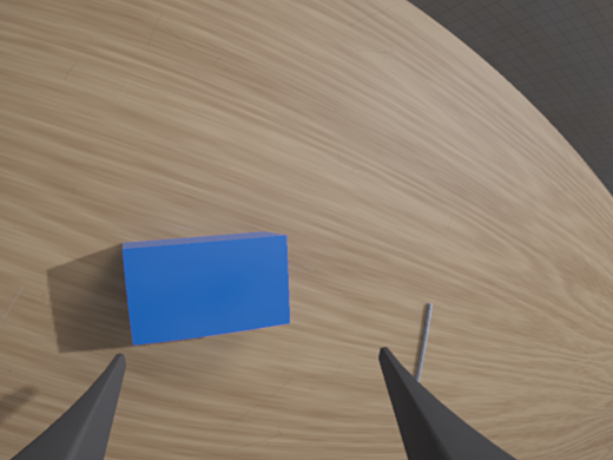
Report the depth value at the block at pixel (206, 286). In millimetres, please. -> 195 mm.
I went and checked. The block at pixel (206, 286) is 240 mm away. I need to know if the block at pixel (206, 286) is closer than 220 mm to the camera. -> No.
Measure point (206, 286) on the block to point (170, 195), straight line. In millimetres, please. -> 76 mm.
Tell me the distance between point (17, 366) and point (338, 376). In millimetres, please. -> 274 mm.
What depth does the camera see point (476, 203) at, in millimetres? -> 411 mm.
